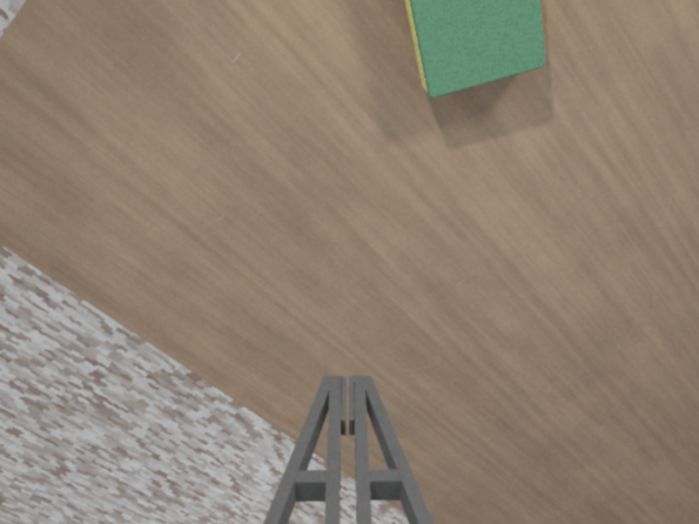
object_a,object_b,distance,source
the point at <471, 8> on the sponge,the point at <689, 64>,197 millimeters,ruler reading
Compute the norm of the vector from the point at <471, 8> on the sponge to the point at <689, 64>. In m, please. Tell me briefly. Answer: No need to estimate: it's 0.197 m.
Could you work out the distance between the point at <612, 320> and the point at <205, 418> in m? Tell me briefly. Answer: 1.688 m
